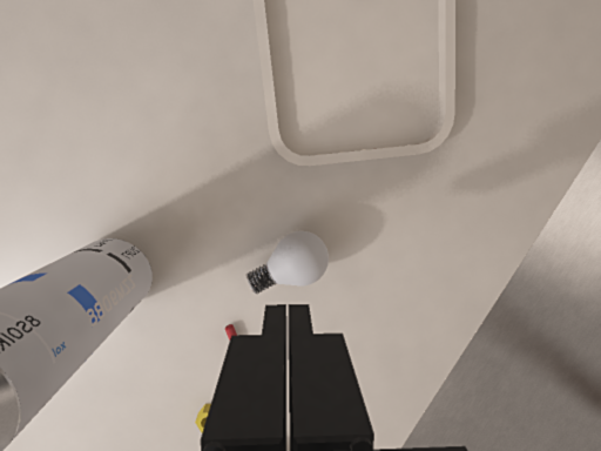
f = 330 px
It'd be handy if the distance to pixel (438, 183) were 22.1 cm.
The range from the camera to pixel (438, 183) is 24.1 cm.
